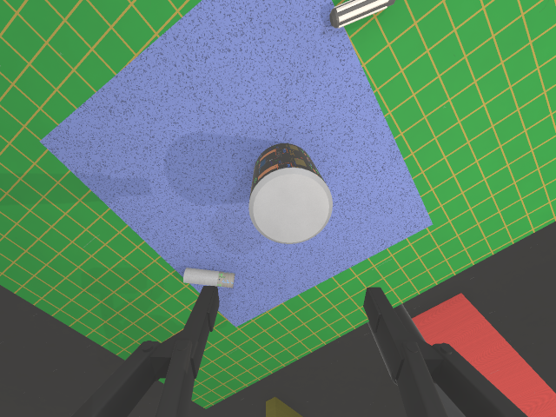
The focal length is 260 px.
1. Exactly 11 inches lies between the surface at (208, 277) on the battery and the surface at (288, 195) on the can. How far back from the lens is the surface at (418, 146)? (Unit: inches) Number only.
16.6
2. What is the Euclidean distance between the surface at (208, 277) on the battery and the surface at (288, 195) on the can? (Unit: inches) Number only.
11
